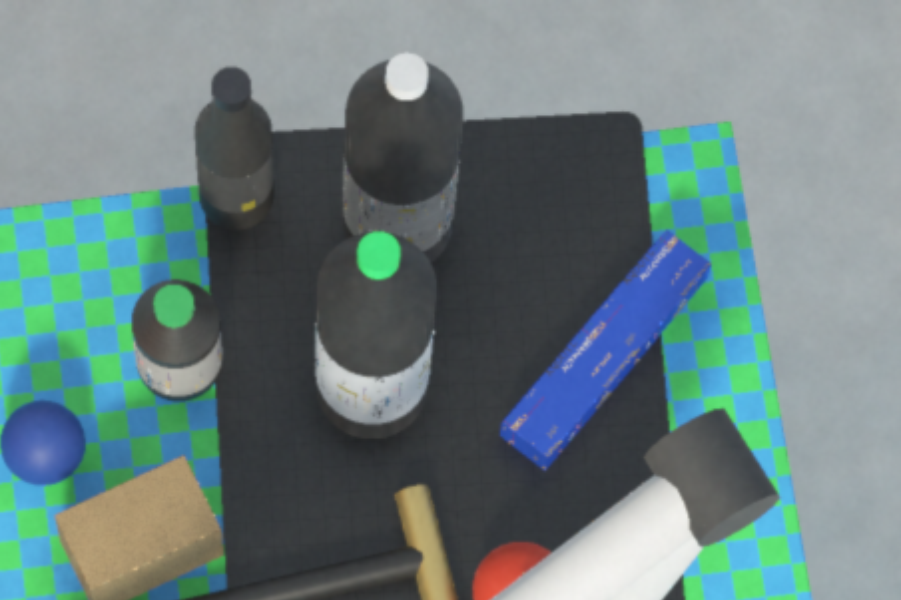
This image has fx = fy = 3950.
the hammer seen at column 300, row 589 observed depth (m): 3.04
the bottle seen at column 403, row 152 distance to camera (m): 2.91
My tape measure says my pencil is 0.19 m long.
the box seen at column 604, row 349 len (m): 0.21
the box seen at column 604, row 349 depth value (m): 3.08
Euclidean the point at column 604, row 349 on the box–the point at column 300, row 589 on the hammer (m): 0.3
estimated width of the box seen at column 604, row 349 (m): 0.05
